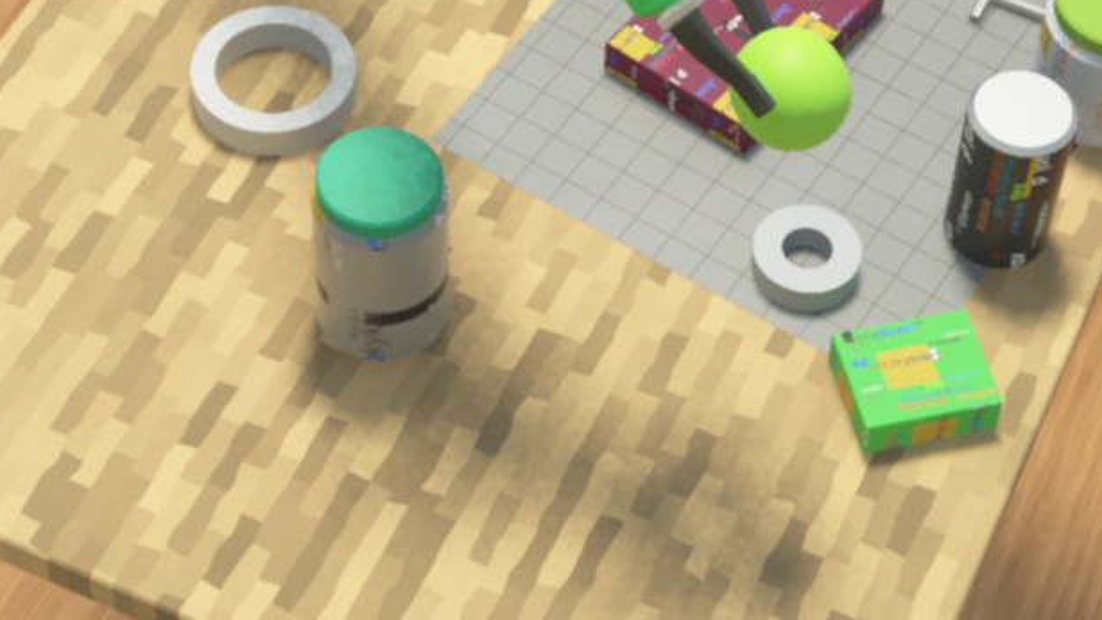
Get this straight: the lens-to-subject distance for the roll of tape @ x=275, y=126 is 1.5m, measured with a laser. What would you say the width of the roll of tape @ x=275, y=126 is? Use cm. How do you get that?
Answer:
Distance from the camera = 150.0 cm, as given
Edges: (192, 80), (355, 80)
Size in pixels = 355 - 192 = 163 px
Focal length ≈ 3020 px
Physical size = distance from the camera · size in pixels / focal length = 150.0 · 163 / 3020 = 8.1 cm
